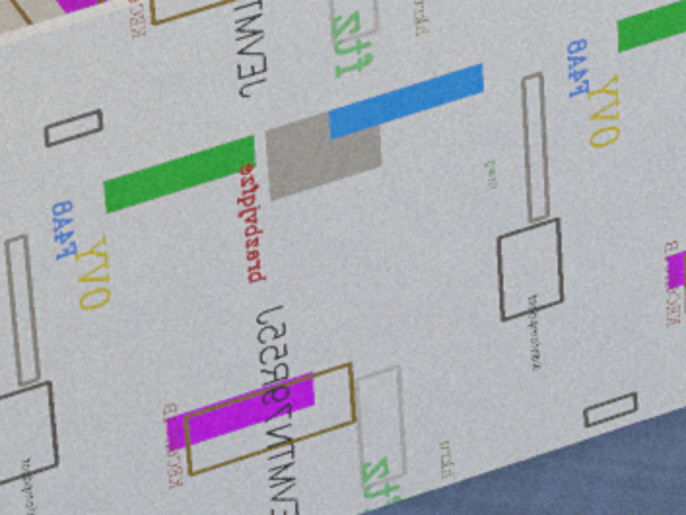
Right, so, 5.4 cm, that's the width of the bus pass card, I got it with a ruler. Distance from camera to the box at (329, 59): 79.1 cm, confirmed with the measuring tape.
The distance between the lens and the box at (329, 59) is 79.1 cm.
